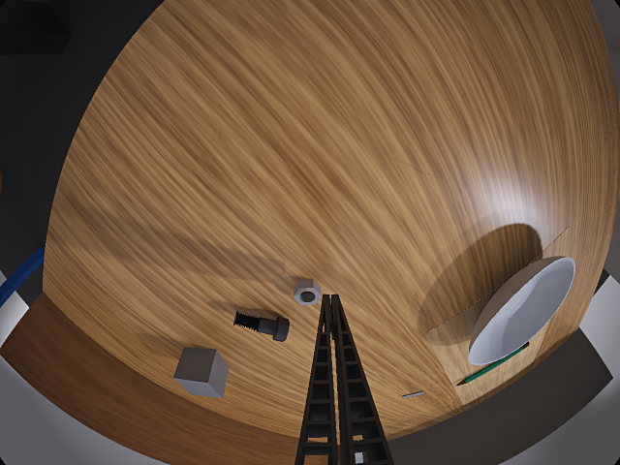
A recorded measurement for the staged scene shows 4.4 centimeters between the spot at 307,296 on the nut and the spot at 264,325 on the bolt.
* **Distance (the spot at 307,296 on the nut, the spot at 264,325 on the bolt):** 4.4 centimeters.
